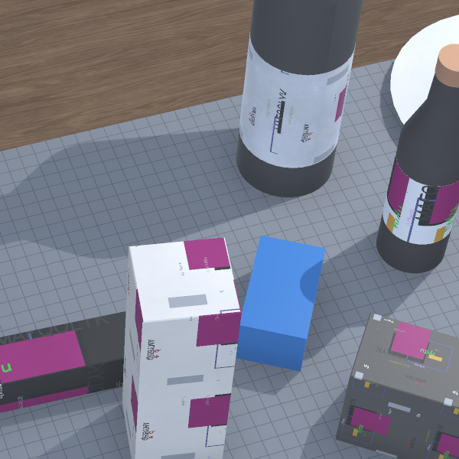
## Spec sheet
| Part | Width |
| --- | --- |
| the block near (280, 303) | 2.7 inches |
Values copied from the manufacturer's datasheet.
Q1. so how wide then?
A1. 2.7 inches

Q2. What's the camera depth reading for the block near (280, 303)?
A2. 67.2 inches

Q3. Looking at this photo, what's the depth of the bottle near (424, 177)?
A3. 66.6 inches

